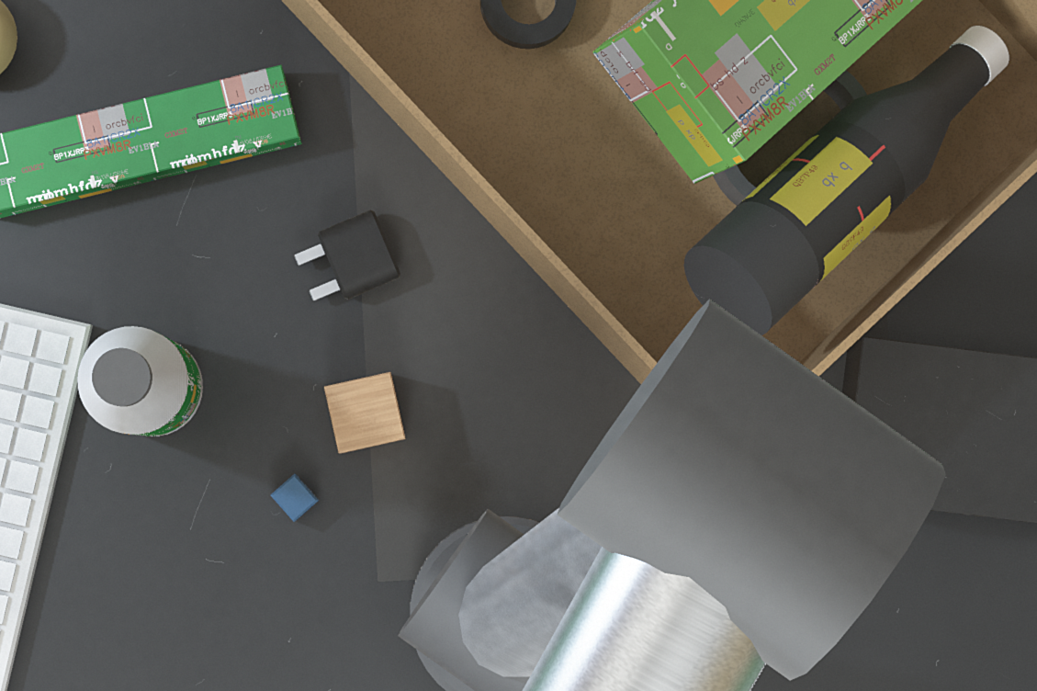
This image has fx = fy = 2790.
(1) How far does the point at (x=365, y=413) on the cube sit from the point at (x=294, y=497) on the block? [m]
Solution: ~0.07 m.
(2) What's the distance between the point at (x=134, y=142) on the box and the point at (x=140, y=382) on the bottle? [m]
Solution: ~0.2 m.
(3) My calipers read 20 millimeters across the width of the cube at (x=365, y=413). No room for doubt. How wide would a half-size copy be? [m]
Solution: 0.01 m.
